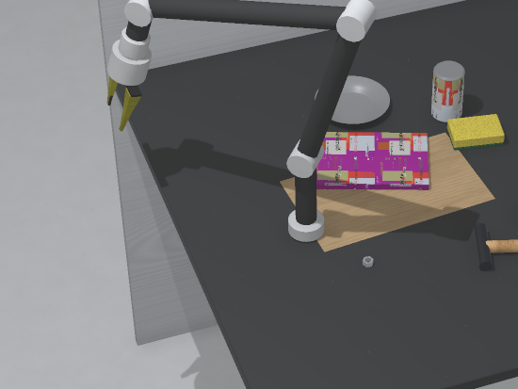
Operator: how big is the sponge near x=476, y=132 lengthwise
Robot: 11 centimeters
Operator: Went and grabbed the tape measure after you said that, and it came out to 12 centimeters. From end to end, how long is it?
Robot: 12 centimeters
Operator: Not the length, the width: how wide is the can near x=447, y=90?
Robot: 7 centimeters
